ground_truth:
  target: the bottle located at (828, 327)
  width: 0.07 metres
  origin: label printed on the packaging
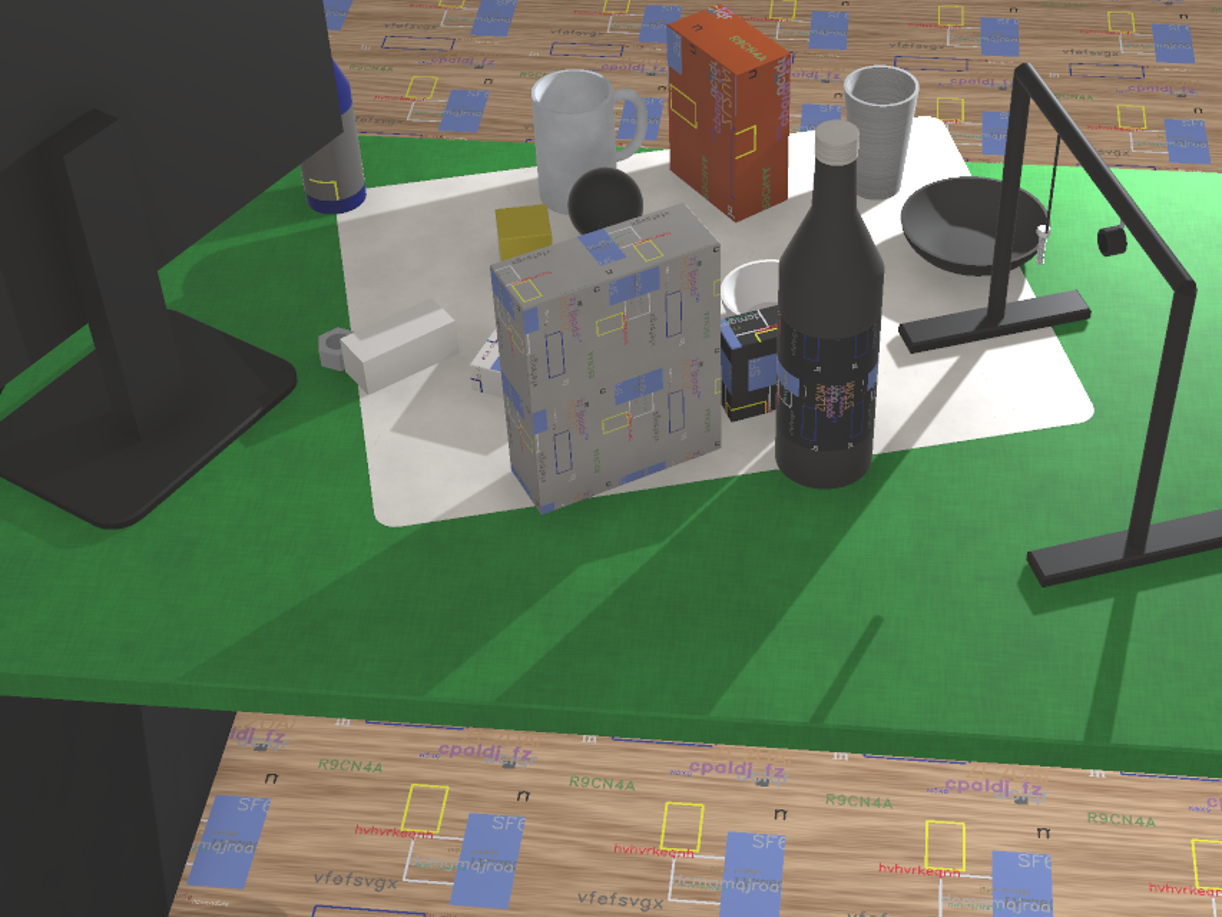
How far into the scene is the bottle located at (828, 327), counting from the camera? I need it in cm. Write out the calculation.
Physical size ≈ 7.0 cm, as given
Endpoints: (777, 303), (881, 305)
Size in the image = √((881 - 777)² + (305 - 303)²) = 104 px
Focal length ≈ 2010 px
Depth = focal length × physical size / size in the image = 2010 × 7.0 / 104 = 135.3 cm
